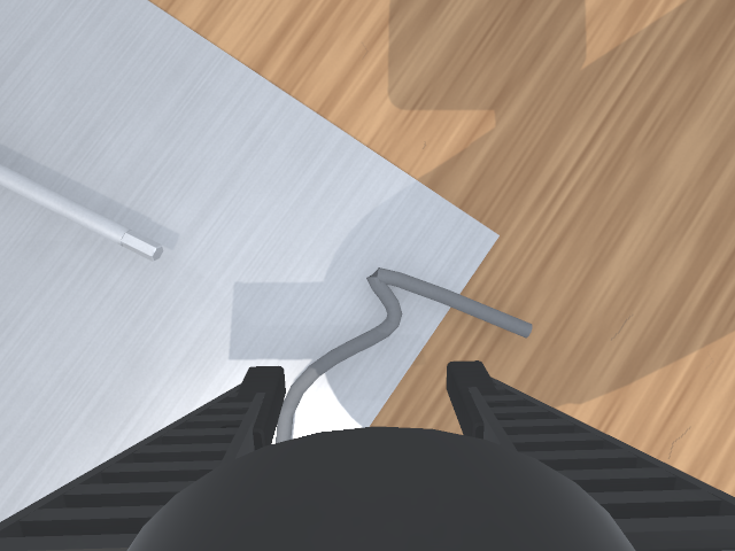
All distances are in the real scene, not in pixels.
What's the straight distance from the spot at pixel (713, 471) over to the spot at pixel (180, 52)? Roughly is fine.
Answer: Approximately 20 cm
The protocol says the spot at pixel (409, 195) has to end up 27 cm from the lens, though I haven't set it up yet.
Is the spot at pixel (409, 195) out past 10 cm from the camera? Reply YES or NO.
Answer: YES
